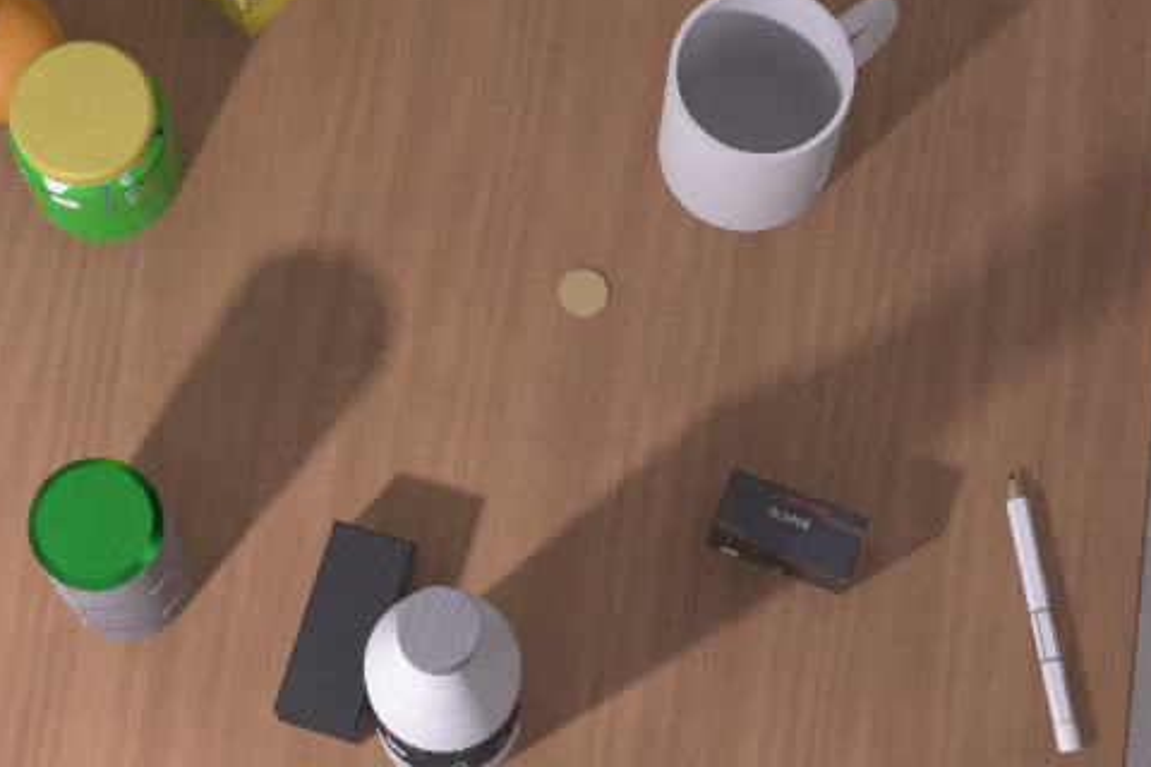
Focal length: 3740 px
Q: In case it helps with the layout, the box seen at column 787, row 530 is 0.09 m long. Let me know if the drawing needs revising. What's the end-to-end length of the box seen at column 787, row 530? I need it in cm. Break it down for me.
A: Physical span ≈ 9.0 cm (given)
There's nothing to calculate: the length is 9.0 cm.
